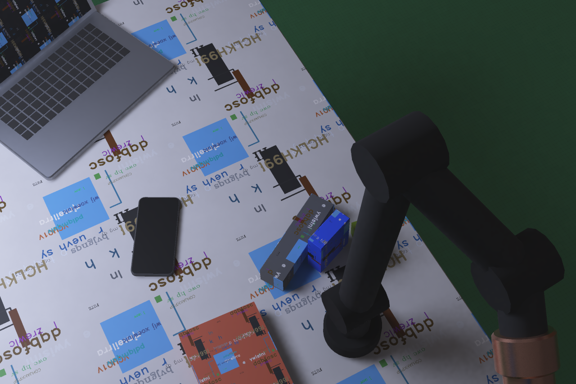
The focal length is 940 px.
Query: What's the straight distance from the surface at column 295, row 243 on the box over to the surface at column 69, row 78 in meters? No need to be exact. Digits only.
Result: 0.6
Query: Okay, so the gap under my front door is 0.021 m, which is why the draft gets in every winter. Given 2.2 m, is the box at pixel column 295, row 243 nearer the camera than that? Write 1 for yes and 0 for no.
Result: 1
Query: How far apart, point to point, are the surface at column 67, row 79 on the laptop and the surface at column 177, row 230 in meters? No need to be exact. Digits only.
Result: 0.4
